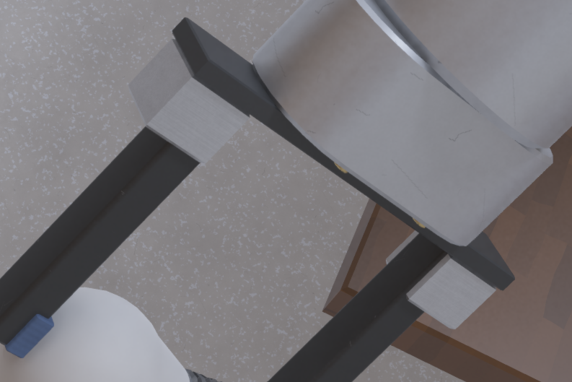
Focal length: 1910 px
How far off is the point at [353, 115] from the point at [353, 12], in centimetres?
2.7 cm
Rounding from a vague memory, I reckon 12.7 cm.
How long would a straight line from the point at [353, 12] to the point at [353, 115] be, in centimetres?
2.7 cm
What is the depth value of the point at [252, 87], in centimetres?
50.1 cm
